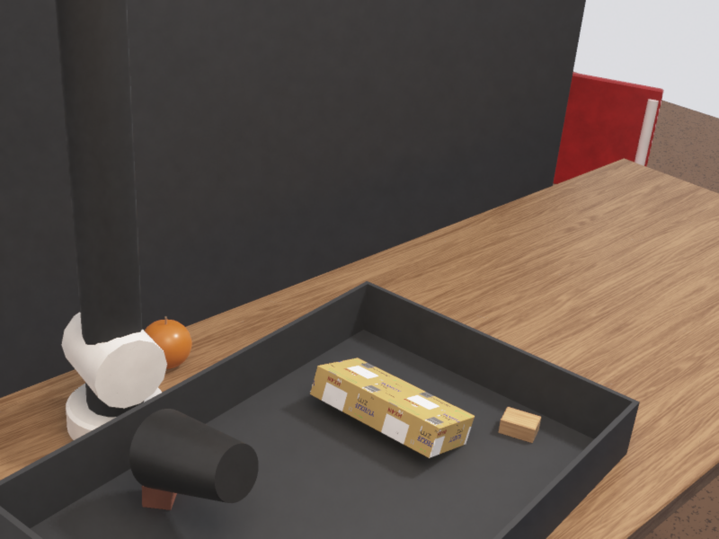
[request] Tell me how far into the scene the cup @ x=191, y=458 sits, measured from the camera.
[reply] 973 mm or so.
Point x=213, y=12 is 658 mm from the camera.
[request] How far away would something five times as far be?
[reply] That would be 3290 mm.
